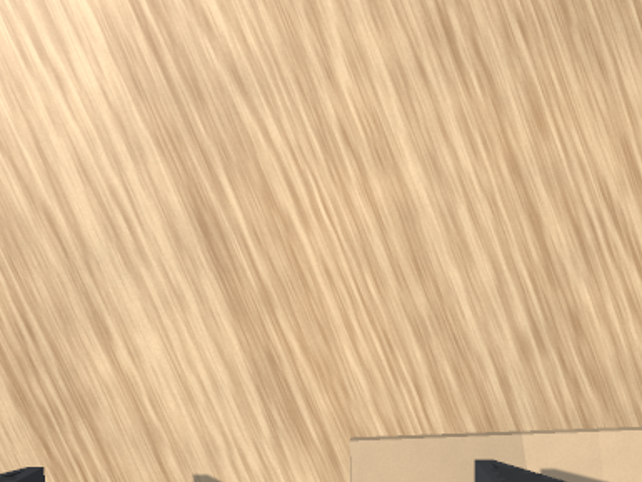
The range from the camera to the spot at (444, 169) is 21 centimetres.
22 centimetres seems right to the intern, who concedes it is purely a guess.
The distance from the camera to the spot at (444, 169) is 21 centimetres.
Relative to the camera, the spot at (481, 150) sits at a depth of 20.9 centimetres.
